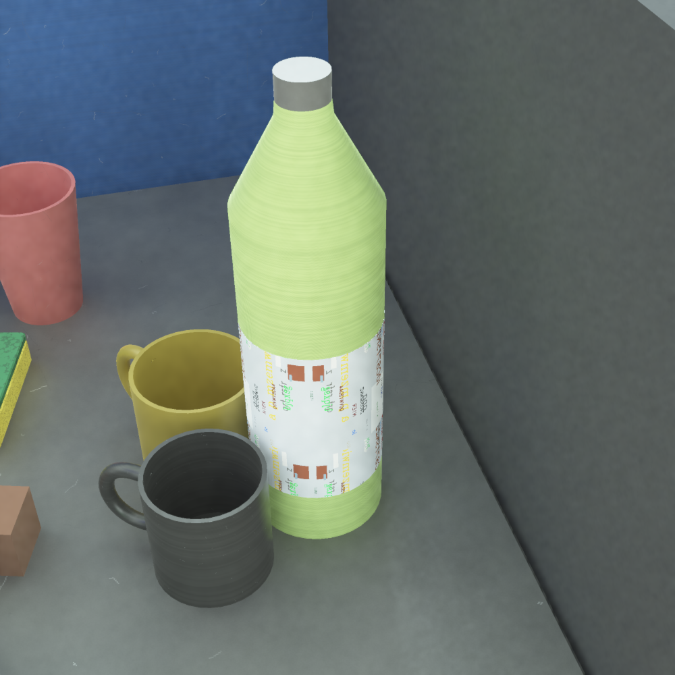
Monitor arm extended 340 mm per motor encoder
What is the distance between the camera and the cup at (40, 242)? ~821 mm
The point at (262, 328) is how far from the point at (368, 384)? ~78 mm
